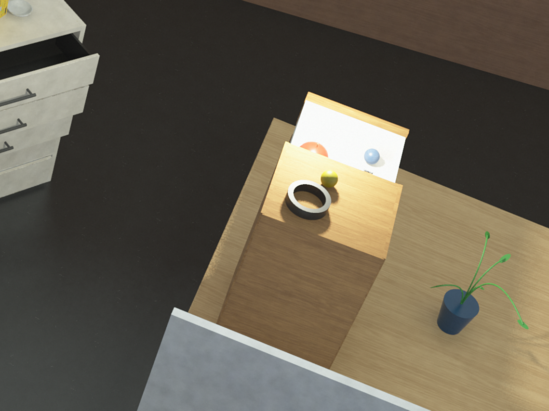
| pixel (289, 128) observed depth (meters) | 3.76 |
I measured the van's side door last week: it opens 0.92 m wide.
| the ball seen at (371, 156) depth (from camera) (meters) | 3.18 |
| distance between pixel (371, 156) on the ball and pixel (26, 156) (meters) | 1.62 |
